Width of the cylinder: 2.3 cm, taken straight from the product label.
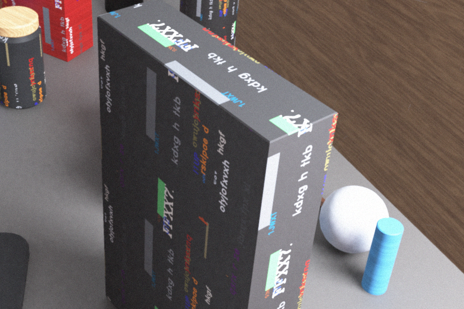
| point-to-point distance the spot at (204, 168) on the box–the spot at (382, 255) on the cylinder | 27.9 cm |
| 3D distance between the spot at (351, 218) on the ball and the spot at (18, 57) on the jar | 43.3 cm |
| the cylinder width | 2.3 cm |
